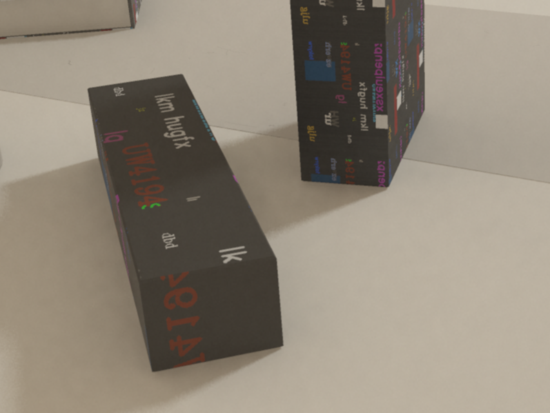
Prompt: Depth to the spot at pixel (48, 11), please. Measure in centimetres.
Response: 69.4

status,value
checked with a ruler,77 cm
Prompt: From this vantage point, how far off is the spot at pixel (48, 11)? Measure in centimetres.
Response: 77

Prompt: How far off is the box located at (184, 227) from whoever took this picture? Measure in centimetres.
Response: 41.9

